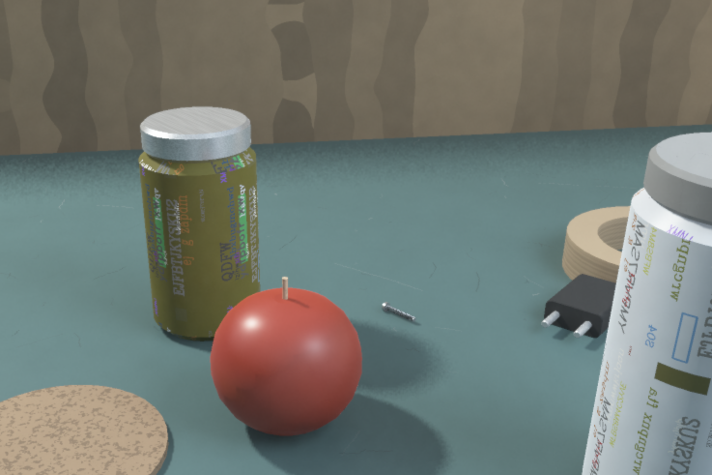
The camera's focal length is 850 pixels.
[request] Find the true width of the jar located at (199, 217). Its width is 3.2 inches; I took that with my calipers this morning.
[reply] 3.2 inches
